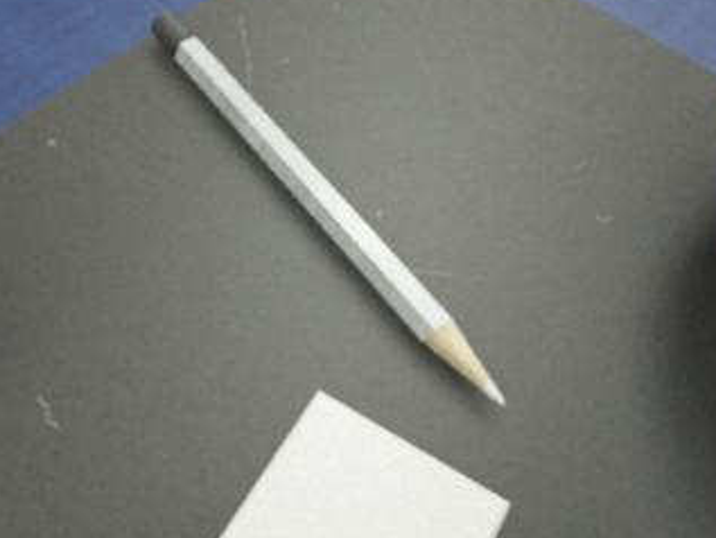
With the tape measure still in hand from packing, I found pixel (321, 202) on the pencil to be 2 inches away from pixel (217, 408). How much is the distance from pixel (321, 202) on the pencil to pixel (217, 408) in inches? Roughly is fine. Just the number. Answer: 2
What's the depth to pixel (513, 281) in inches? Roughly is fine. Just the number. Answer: 6
